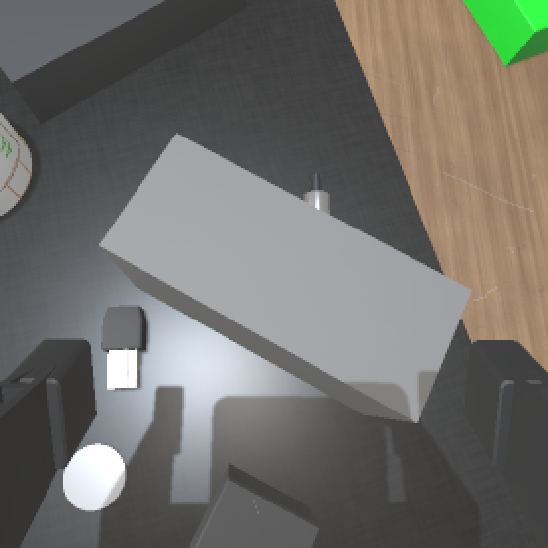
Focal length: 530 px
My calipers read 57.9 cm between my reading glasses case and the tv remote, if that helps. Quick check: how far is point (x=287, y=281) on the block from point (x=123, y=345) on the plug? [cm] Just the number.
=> 8.6
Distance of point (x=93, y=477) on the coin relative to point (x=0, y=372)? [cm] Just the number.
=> 5.9
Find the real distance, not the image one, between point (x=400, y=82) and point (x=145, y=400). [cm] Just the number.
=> 20.5
